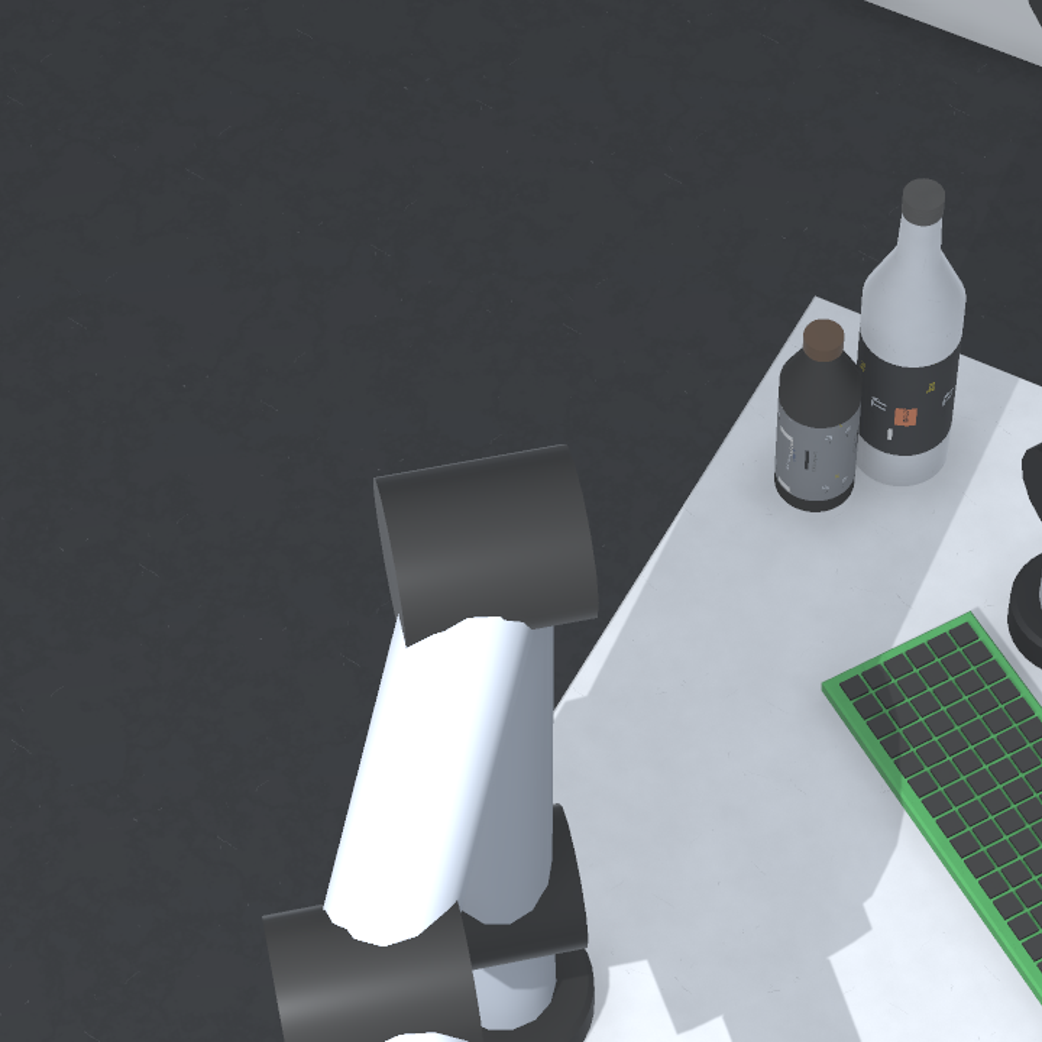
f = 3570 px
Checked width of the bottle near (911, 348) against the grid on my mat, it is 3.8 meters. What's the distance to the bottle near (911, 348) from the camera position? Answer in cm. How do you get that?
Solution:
3.8 meters can't be right, so I'll go by the picture.
Physical size ≈ 7.4 cm
Edge pixels: (860, 327), (961, 337)
Size in pixels = √((961 − 860)² + (337 − 327)²) = 101 px
Depth = focal length × physical size ÷ size in pixels = 3570 × 7.4 ÷ 101 = 261.6 cm
